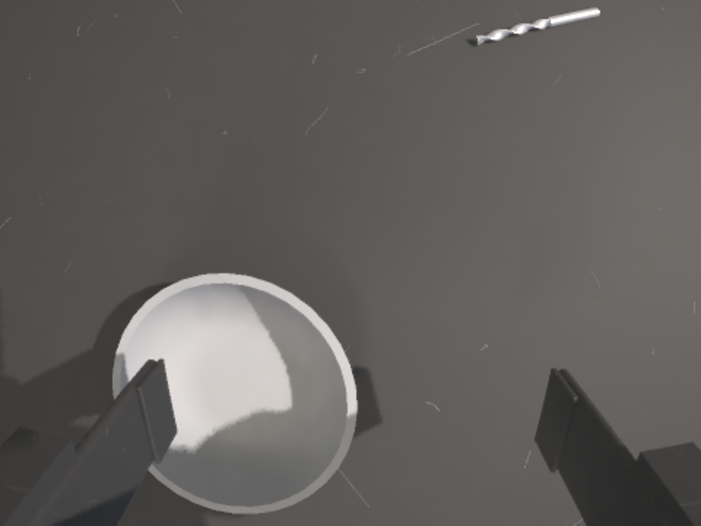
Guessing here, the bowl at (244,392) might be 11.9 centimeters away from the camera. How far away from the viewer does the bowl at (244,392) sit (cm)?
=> 15.9
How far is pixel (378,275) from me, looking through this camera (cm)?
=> 16.3
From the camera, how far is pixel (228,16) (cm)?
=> 16.1
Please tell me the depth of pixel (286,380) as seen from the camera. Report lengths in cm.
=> 16
